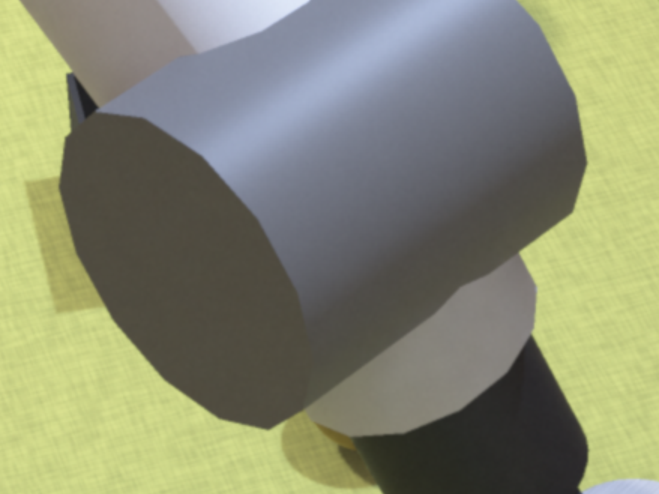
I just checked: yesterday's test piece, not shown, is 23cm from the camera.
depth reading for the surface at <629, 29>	210.2cm
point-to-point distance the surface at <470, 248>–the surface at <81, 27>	13.4cm
